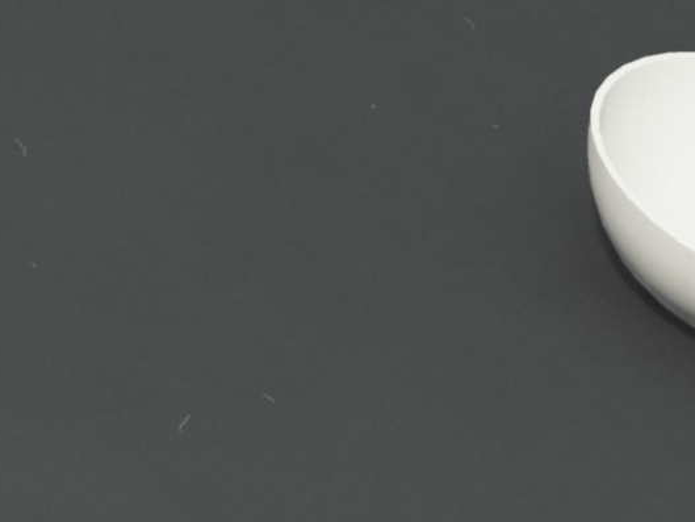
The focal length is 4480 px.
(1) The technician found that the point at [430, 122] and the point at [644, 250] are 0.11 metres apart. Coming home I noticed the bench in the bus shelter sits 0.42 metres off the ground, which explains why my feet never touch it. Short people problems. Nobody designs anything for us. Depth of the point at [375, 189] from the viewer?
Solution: ~1.4 metres
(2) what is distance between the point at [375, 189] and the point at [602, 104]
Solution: ~0.08 metres
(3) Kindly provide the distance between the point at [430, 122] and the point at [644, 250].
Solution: 0.11 metres
